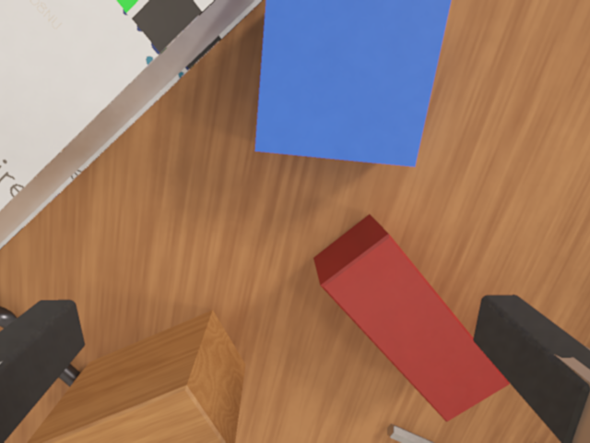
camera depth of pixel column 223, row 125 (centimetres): 13.4
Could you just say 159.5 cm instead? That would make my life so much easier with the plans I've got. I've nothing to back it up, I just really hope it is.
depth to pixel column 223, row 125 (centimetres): 13.4
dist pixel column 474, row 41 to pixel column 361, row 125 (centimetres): 6.5
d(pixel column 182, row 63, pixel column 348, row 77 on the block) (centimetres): 6.2
